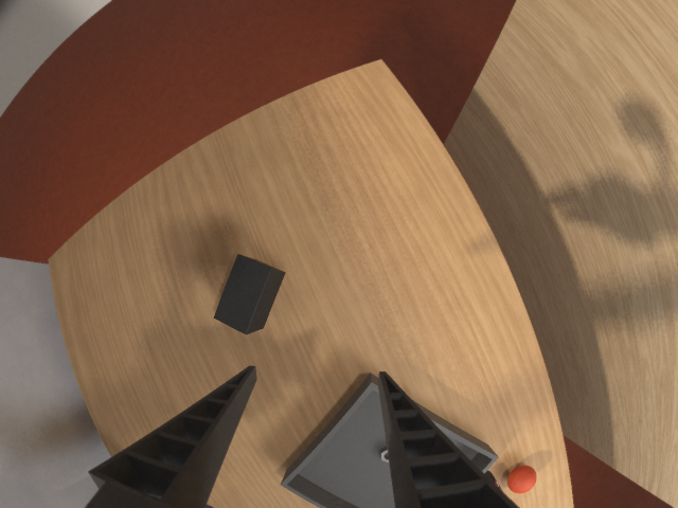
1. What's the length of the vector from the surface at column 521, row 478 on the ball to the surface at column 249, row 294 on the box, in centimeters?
41.3 cm.
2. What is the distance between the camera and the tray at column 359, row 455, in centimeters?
30.1 cm.
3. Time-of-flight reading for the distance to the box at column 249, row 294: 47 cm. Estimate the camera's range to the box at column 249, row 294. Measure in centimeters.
47 cm.
